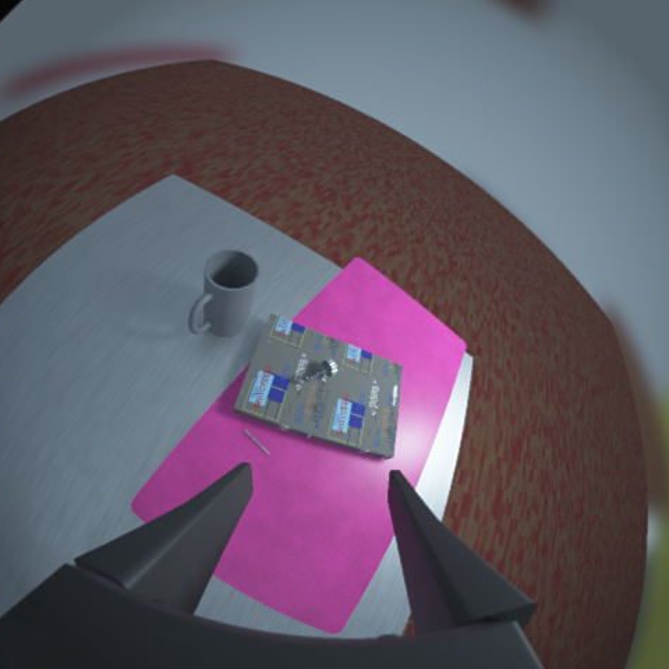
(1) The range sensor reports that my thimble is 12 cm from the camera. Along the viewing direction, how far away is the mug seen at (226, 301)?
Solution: 32 cm
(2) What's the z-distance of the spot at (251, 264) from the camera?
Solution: 35 cm
